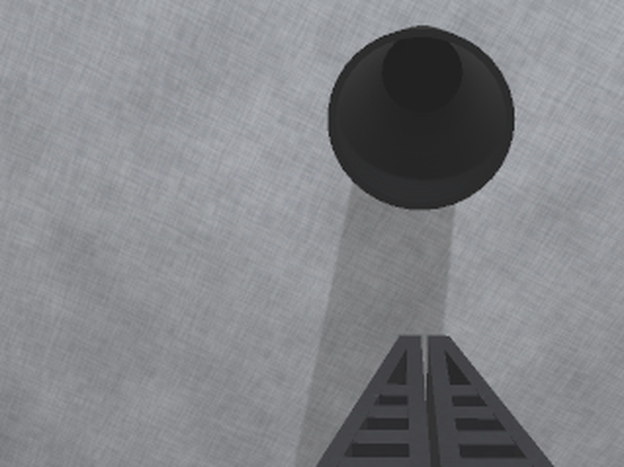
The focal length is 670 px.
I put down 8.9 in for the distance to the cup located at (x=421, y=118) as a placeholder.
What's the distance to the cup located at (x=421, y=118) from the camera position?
12.6 in or so.
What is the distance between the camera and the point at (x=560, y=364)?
I'd say 14.8 in.
